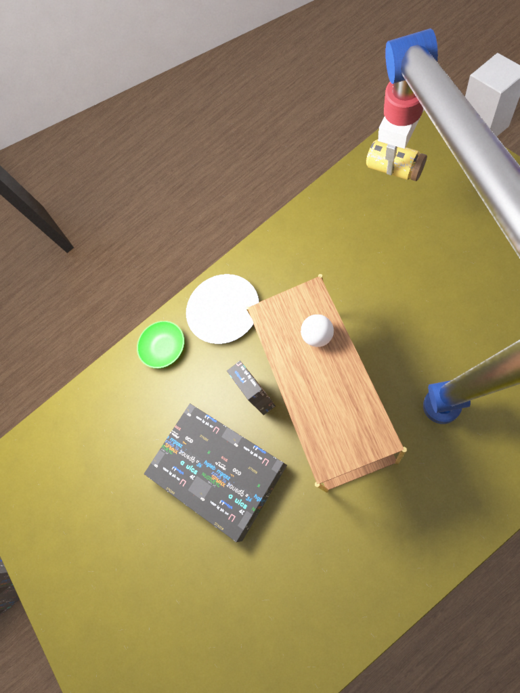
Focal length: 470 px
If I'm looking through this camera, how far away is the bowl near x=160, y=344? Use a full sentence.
The camera is separated from the bowl near x=160, y=344 by 133.6 cm.
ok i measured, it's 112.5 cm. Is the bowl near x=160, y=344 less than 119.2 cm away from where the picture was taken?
Yes.
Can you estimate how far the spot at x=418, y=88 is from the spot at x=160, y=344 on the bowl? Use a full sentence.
The 3D distance between the spot at x=160, y=344 on the bowl and the spot at x=418, y=88 comes to 76.1 cm.
